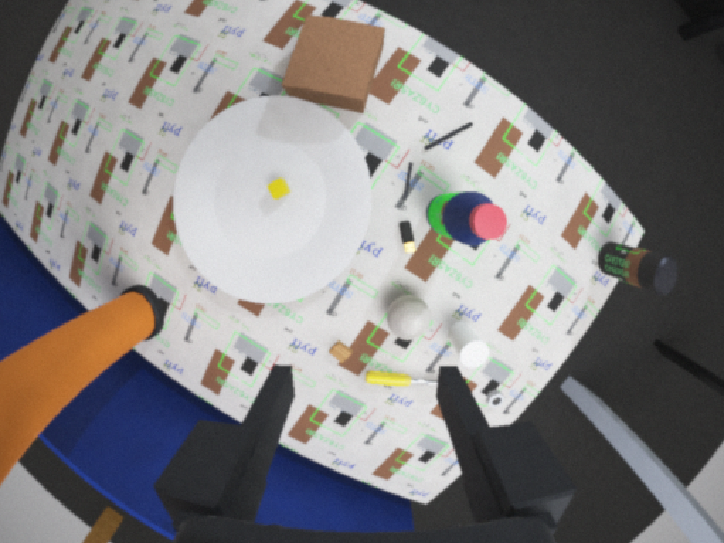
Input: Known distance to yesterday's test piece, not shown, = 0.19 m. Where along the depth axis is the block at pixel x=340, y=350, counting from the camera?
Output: 0.432 m
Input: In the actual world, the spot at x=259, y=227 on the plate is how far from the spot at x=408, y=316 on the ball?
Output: 0.221 m
